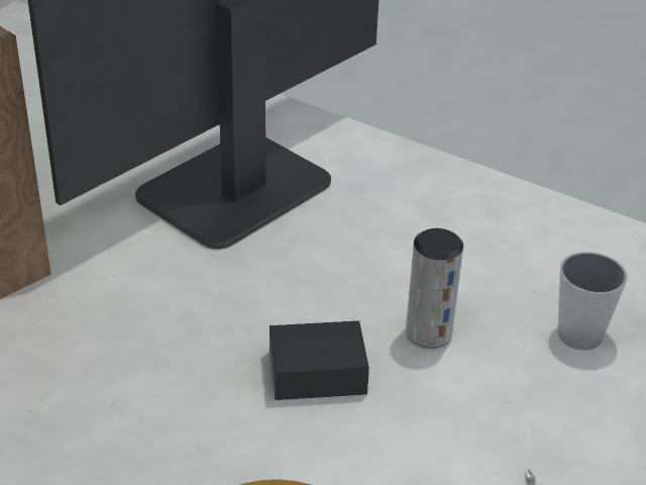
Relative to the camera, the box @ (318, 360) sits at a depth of 1.24 m.
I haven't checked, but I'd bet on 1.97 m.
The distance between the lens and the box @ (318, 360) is 1.24 m.
